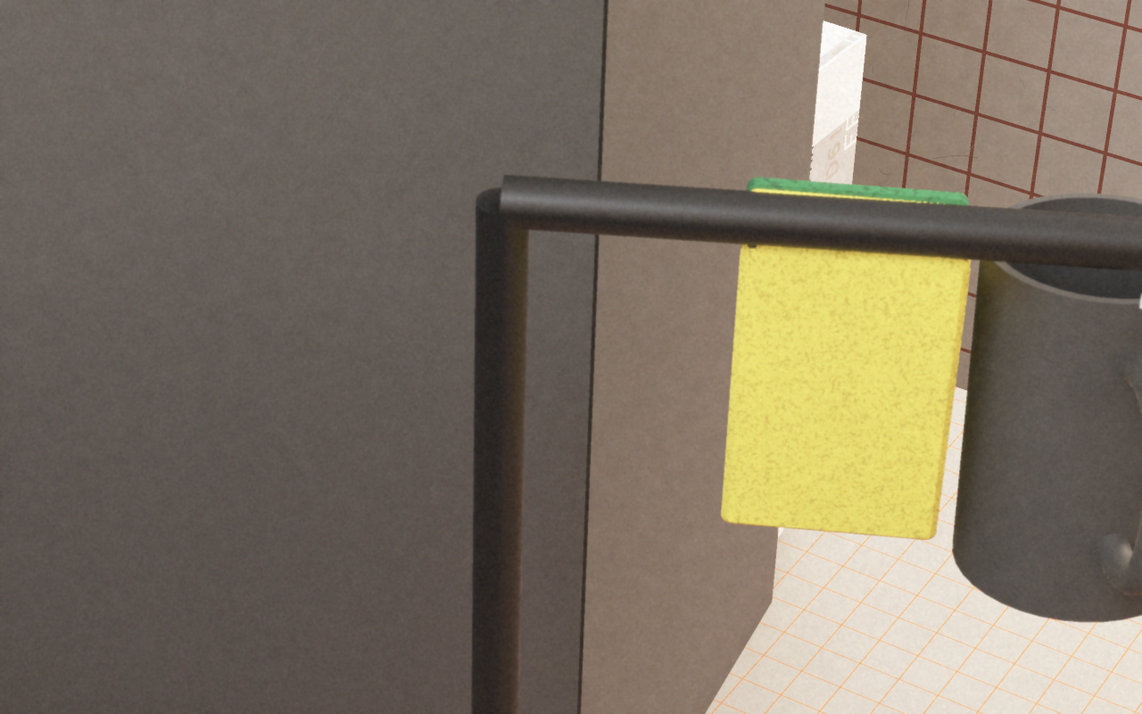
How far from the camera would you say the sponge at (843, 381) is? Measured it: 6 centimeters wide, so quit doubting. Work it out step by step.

True size: about 6.0 cm (from the question)
Endpoints: (730, 383), (953, 400)
Size in the image = sqrt((953 - 730)^2 + (400 - 383)^2) = 224 px
Focal length: about 2720 px
Distance from the camera = focal length * true size / size in the image = 2720 * 6.0 / 224 = 72.9 cm
